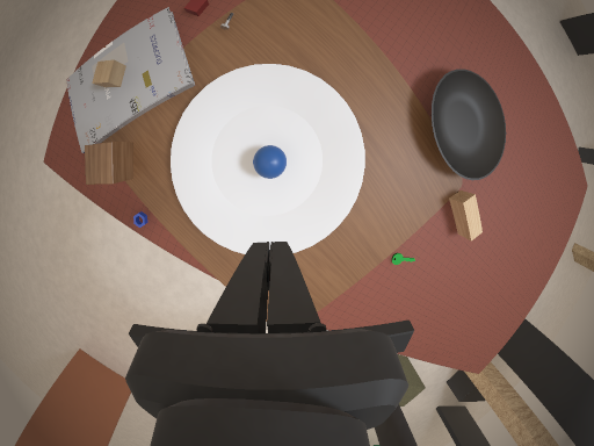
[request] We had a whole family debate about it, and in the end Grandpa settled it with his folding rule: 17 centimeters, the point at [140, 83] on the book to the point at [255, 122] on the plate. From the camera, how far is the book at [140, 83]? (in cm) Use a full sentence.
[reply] Relative to the camera, the book at [140, 83] sits at a depth of 23.4 centimeters.
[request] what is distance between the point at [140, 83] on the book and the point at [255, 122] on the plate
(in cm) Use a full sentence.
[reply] Measured in 3D, the distance from the point at [140, 83] on the book to the point at [255, 122] on the plate is 17 centimeters.
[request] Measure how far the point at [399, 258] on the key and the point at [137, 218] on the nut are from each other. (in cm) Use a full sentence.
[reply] A straight line from the point at [399, 258] on the key to the point at [137, 218] on the nut would be 39.6 centimeters long.
